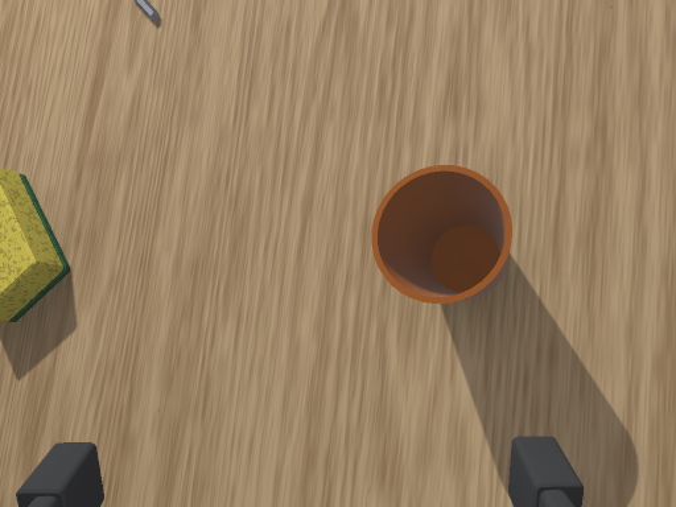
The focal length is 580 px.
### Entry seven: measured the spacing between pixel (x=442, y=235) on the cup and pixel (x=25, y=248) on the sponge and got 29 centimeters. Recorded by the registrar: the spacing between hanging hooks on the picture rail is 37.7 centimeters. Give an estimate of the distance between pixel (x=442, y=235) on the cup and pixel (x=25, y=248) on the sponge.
29 centimeters

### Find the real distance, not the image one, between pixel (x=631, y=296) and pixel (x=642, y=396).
4.9 centimeters

